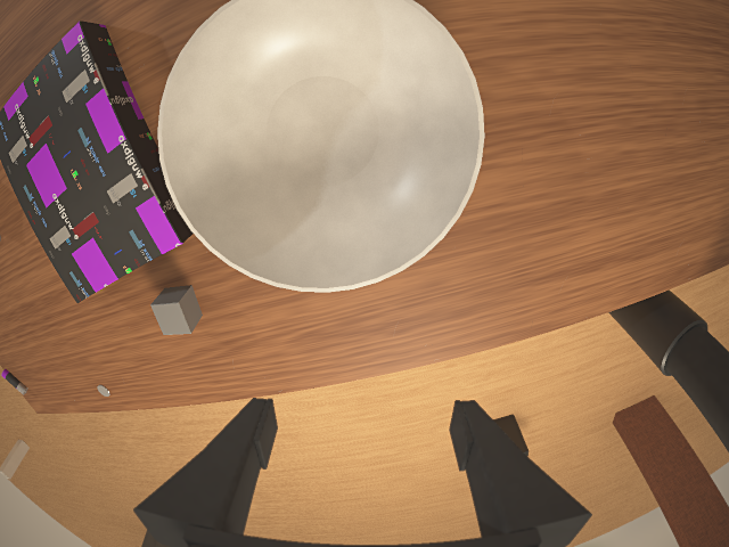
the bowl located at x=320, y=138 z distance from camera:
23.3 cm
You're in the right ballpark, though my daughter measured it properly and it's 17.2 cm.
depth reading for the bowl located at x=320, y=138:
17.2 cm
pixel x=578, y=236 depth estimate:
20.2 cm
